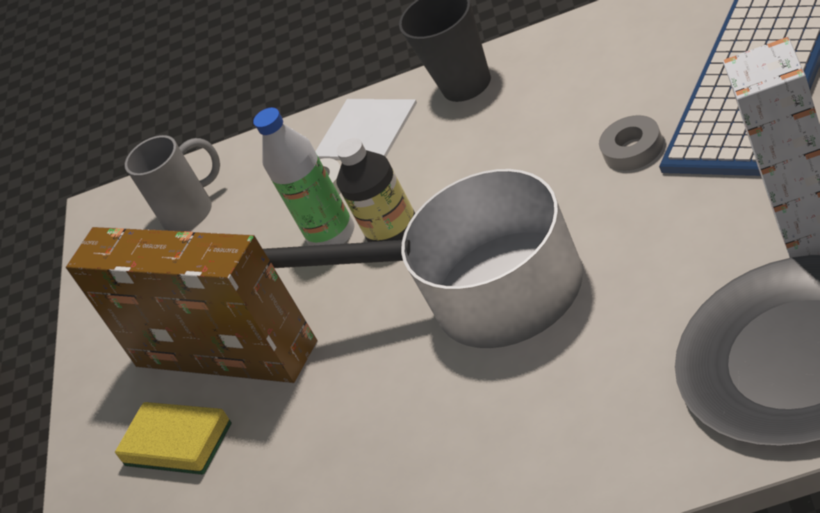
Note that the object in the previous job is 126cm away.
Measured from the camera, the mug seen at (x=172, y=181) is 216cm away.
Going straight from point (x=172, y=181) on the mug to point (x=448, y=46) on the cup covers 36cm.
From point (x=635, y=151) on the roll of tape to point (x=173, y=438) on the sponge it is 58cm.
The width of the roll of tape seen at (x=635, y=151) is 7cm.
